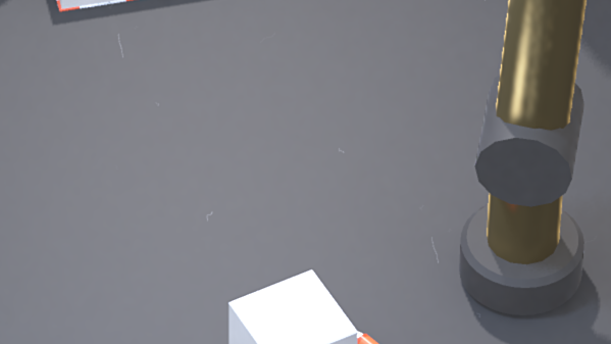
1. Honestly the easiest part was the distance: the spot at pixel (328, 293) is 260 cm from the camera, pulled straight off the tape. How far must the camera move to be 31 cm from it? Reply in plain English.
That would be 229 cm.
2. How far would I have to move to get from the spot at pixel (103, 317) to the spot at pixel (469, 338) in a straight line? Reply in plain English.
I get 24 cm.
